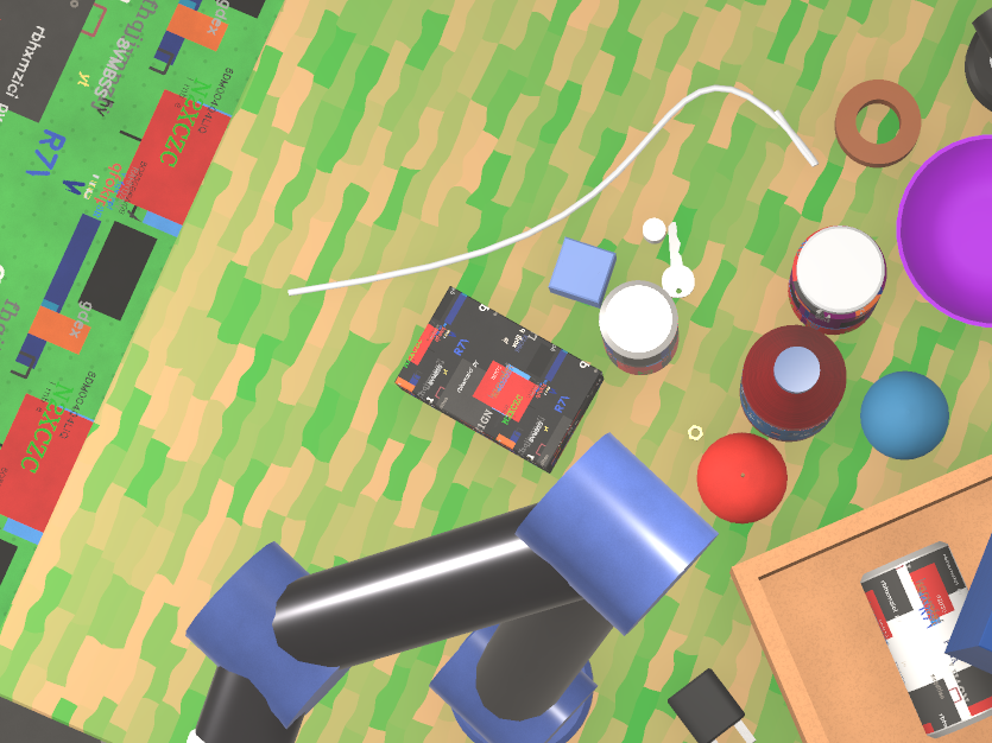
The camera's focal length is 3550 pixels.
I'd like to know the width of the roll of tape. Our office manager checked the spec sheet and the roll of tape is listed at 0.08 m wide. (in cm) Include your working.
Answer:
True size ~ 8.0 cm (as stated)
So the width is 8.0 cm.
